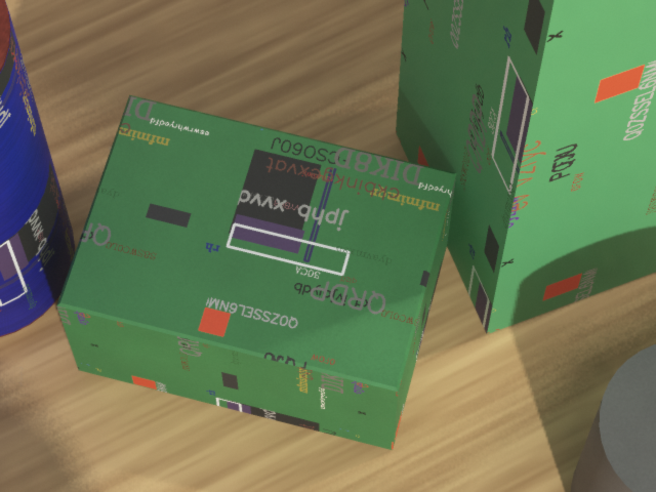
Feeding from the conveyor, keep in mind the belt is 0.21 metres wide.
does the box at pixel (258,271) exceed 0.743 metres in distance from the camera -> Nope
